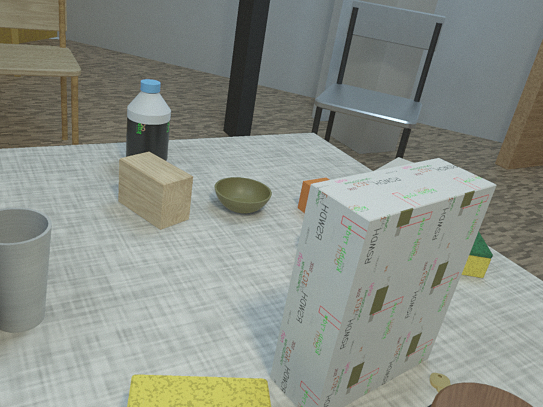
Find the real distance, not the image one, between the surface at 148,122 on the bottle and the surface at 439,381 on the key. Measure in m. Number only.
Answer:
0.541
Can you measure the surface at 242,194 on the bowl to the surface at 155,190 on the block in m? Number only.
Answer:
0.171
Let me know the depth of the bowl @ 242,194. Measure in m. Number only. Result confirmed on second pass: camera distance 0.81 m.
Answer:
0.81
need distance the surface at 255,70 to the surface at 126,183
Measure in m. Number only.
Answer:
2.214
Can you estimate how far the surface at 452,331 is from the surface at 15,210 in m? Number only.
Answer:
0.484
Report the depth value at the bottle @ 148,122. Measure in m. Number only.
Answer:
0.8
